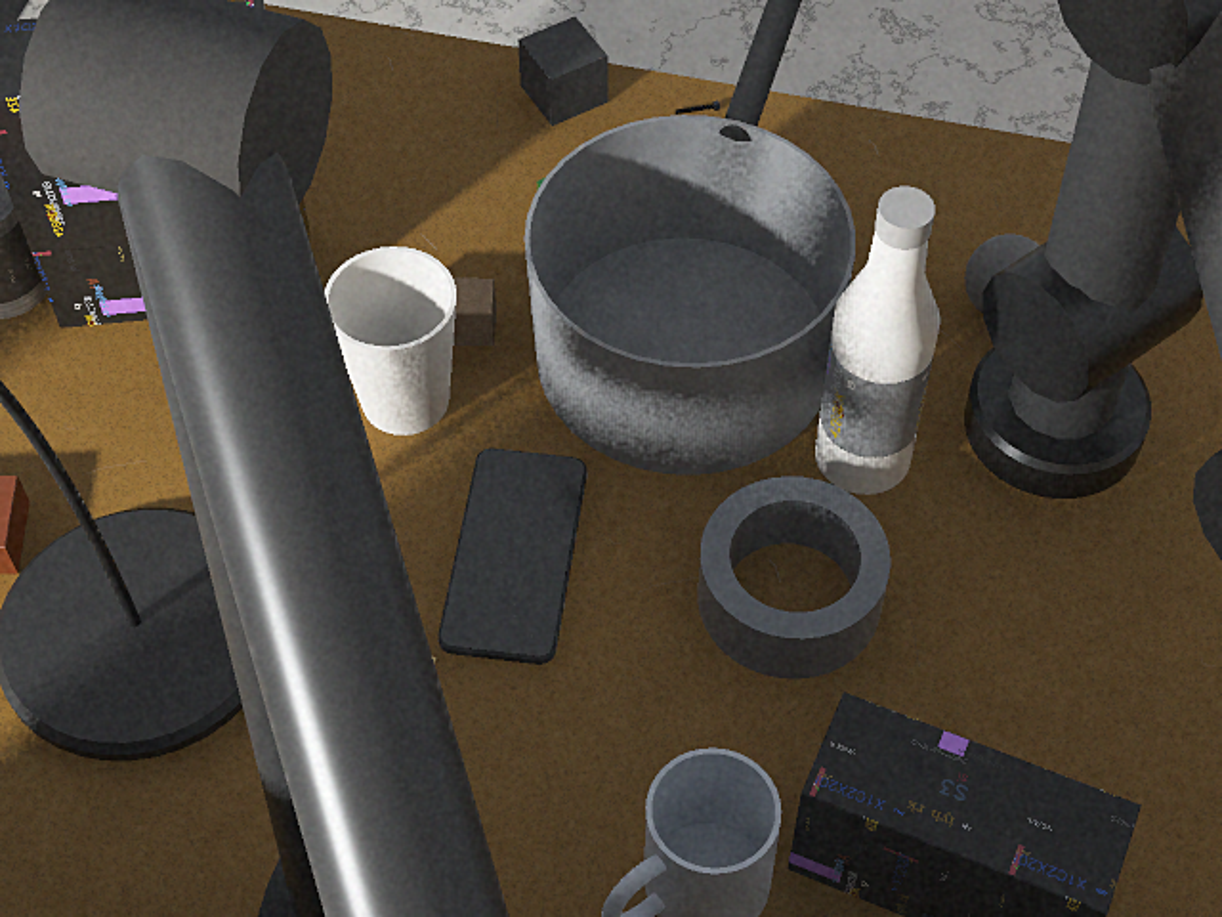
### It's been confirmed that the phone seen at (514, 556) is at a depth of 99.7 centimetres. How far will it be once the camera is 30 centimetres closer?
69.7 centimetres.

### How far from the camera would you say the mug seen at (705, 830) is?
91.6 centimetres.

